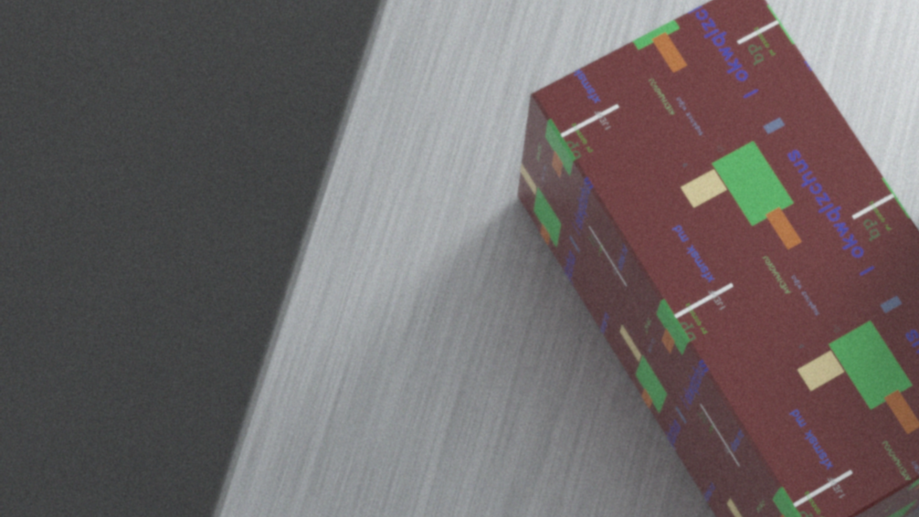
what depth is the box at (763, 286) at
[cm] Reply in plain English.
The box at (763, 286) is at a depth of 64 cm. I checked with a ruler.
The z-distance from the camera to the box at (763, 286) is 64 cm.
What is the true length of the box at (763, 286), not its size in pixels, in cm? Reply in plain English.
The overall length of the box at (763, 286) works out to 16.1 cm.
